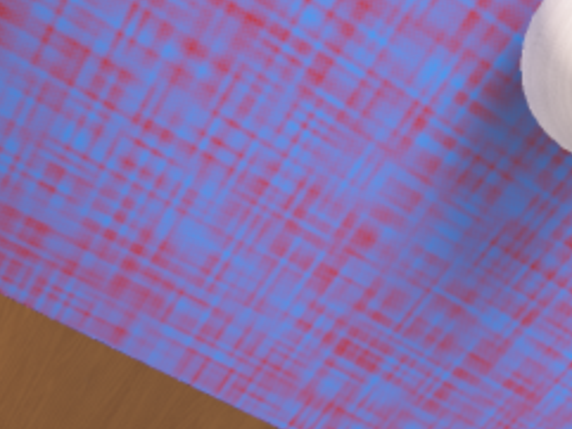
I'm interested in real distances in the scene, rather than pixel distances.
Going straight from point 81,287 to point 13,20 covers 102 mm.
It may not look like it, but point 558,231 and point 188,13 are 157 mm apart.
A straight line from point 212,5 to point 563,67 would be 116 mm long.
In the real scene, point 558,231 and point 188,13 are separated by 157 mm, point to point.
